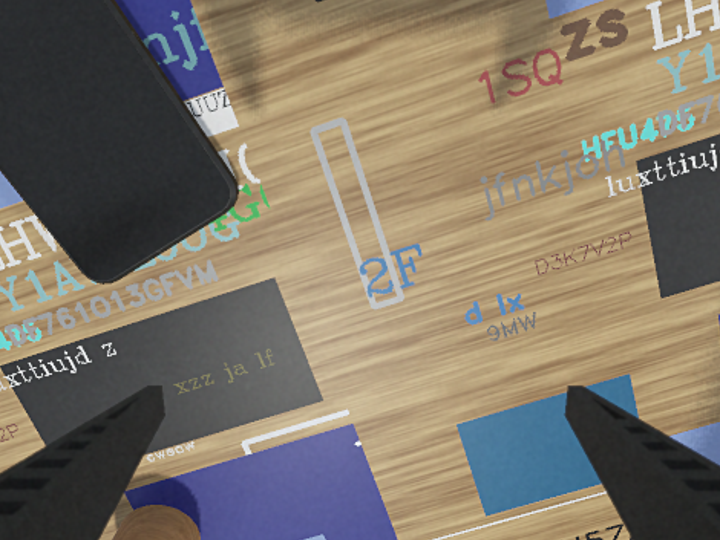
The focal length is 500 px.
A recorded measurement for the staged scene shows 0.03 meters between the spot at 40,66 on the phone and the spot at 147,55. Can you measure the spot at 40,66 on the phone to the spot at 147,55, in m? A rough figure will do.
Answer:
0.03
